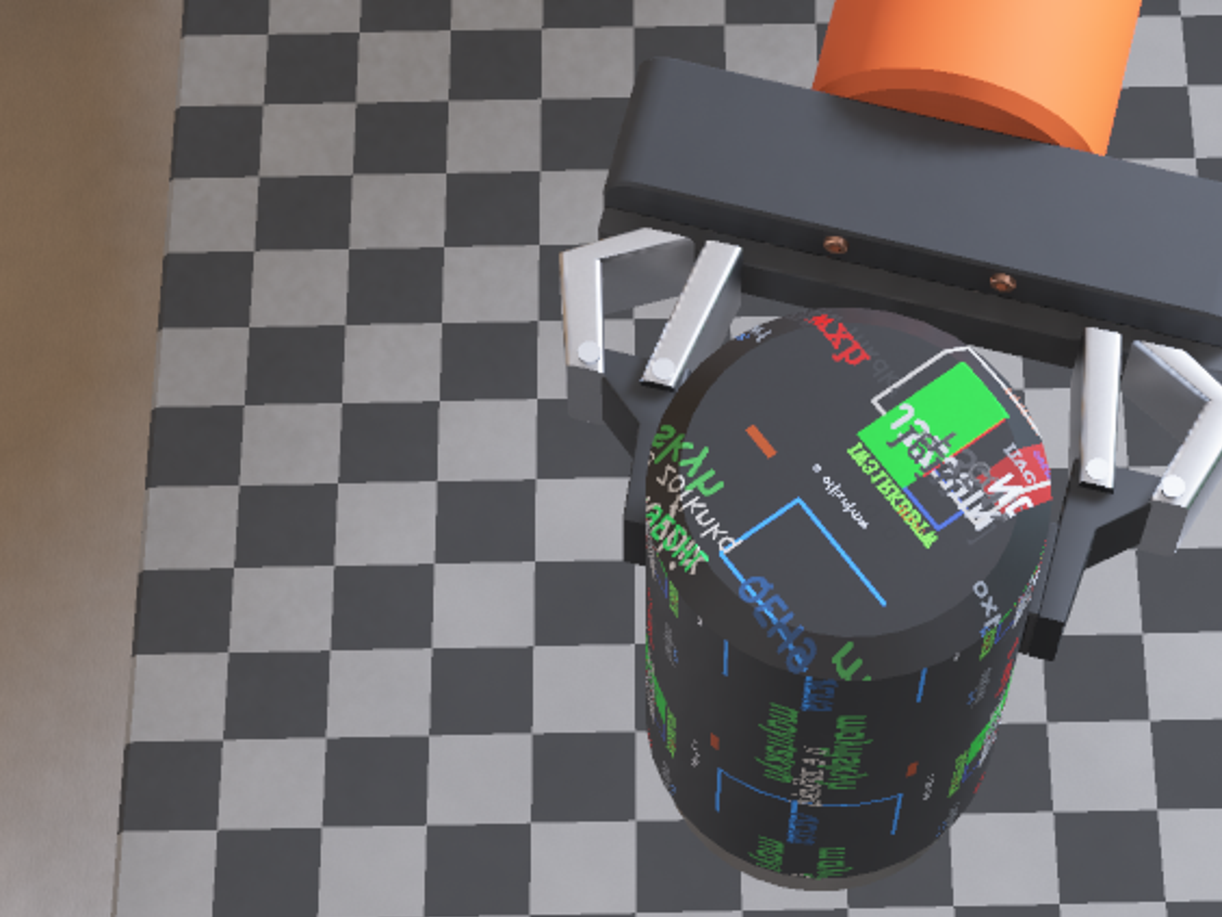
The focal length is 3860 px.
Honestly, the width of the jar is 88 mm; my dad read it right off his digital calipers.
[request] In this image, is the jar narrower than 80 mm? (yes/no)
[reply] no
